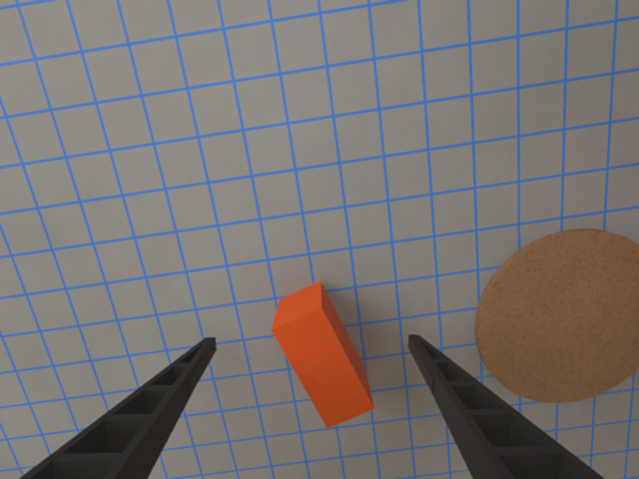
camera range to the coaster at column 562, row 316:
156 millimeters
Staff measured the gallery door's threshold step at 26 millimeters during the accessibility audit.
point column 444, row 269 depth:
154 millimeters
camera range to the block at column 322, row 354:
131 millimeters
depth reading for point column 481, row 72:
135 millimeters
